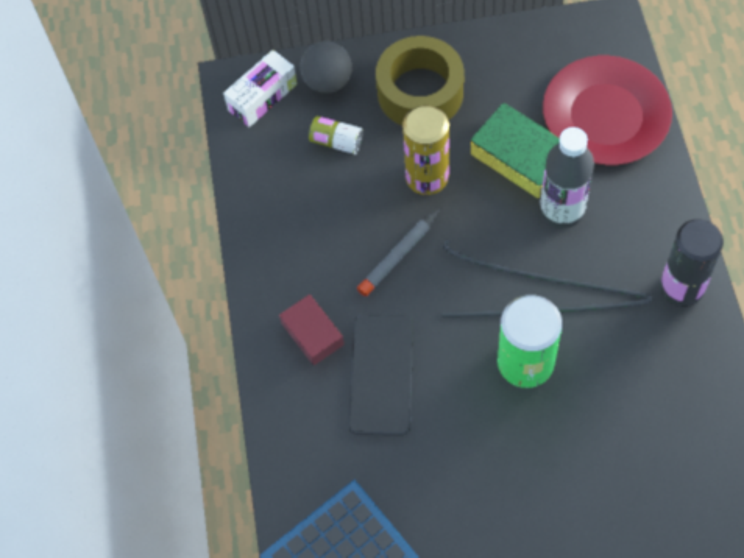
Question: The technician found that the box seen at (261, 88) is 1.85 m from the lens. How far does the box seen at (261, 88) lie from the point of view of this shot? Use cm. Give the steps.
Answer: Depth: about 185.0 cm (given)
No estimate is needed, so the answer is 185.0 cm.
